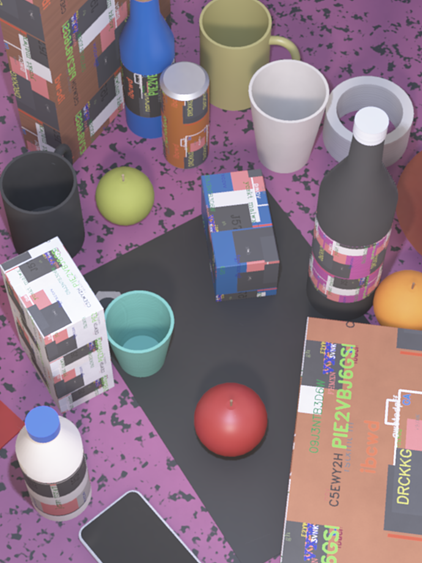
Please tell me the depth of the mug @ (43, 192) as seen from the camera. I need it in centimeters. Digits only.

142.5

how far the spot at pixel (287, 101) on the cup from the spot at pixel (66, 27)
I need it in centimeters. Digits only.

28.8

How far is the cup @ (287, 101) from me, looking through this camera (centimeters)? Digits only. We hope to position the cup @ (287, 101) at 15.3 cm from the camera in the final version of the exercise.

146.6

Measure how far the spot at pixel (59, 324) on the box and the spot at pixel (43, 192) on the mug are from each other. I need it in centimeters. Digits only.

27.8

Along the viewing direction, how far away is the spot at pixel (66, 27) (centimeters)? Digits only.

130.5

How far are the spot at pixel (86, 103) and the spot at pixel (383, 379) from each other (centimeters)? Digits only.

45.3

